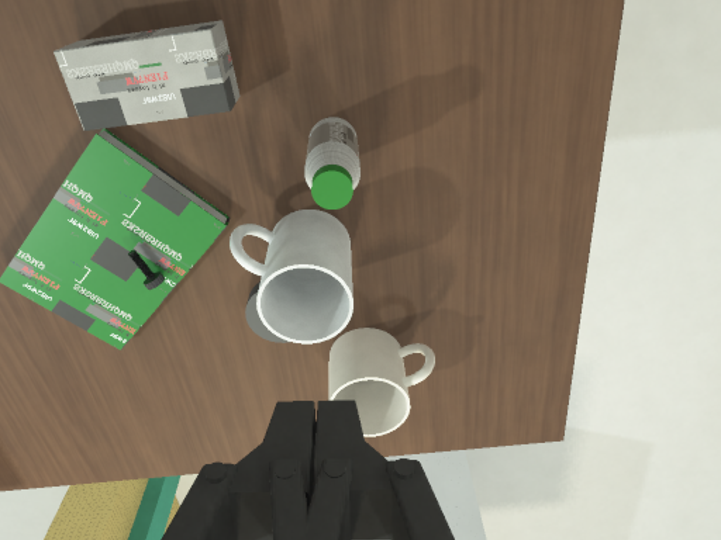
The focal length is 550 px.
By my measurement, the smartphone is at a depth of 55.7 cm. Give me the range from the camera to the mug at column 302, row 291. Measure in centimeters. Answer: 53.8
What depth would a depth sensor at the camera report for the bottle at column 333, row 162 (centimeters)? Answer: 40.1
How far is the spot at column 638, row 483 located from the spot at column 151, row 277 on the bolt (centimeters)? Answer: 223.2
